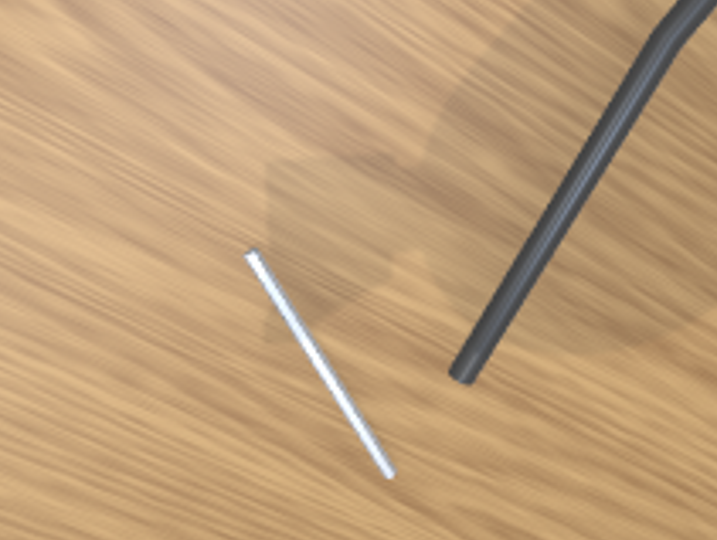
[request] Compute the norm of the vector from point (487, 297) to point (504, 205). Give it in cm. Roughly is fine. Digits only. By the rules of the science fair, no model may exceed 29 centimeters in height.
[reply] 2
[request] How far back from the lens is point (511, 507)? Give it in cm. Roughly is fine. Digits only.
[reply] 19
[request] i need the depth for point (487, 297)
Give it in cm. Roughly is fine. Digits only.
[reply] 17
